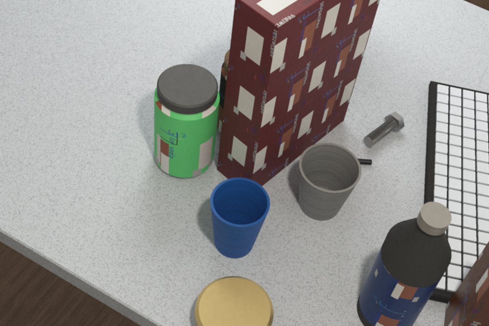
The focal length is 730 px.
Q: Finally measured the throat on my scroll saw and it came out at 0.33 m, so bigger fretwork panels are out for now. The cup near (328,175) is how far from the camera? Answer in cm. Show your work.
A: Actual size ≈ 7.1 cm
Edges: (299, 181), (358, 182)
Apparent size = √((358 - 299)² + (182 - 181)²) = 59 px
Depth = focal length · actual size / apparent size = 730 · 7.1 / 59 = 87.8 cm
